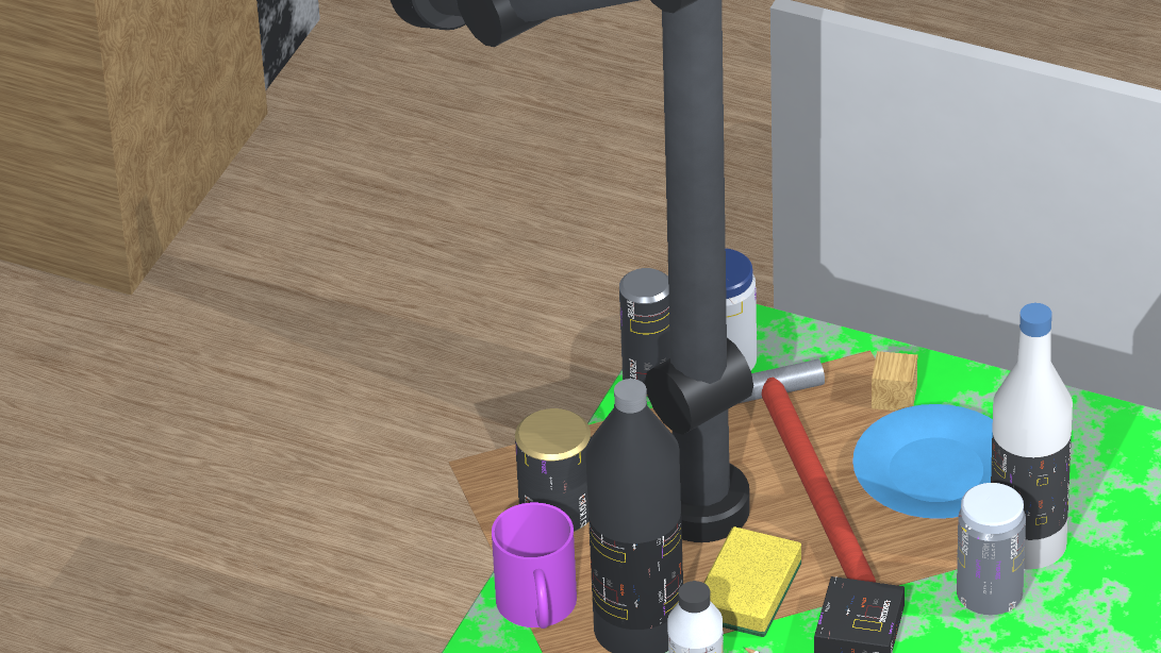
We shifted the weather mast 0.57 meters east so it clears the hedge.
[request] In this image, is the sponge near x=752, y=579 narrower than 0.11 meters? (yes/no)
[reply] yes
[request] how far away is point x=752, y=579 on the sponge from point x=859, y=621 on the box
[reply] 0.12 meters
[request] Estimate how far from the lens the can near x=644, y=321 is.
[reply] 5.11 meters
